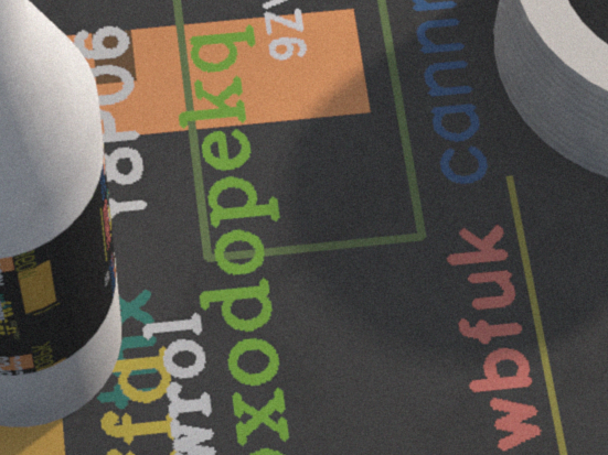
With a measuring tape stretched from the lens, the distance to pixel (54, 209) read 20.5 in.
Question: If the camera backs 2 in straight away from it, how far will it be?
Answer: 22.5 in

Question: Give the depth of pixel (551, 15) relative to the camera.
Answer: 25.4 in

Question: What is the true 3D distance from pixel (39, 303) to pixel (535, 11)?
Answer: 7.3 in

